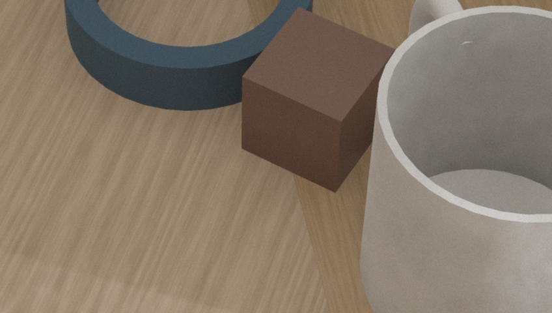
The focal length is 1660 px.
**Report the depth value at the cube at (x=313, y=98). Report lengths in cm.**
Estimated at 58.6 cm.

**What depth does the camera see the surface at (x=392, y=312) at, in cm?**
Approximately 56.3 cm.

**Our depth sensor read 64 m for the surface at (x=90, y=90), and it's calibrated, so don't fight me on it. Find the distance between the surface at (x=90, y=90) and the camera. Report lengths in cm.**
64 m can't be right. It looks like about 64 cm.

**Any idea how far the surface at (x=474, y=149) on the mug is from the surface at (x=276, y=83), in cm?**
Approximately 7.7 cm.

